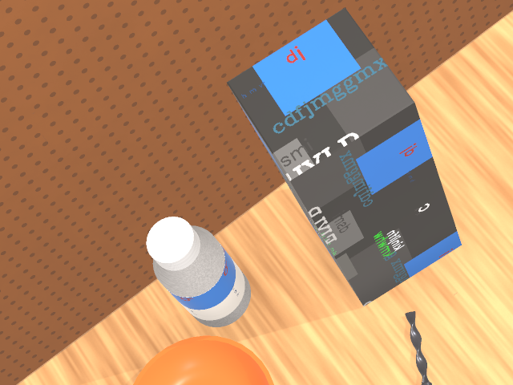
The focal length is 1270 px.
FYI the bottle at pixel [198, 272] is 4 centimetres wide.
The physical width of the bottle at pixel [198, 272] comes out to 4 centimetres.
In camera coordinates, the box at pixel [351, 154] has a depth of 61.4 centimetres.
